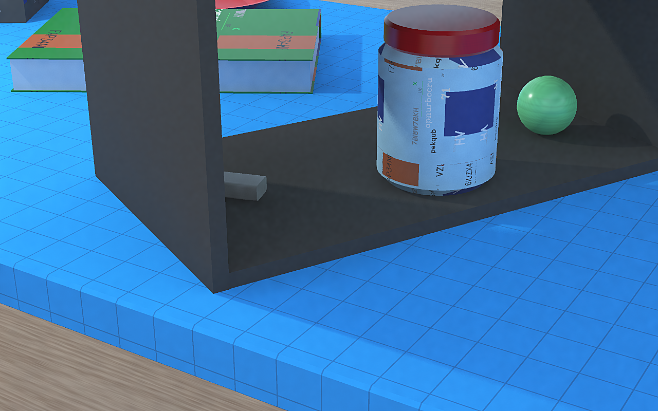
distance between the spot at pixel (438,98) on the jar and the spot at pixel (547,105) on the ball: 12.9cm
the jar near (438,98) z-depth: 58.4cm
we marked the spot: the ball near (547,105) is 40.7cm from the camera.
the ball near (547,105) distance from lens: 40.7cm
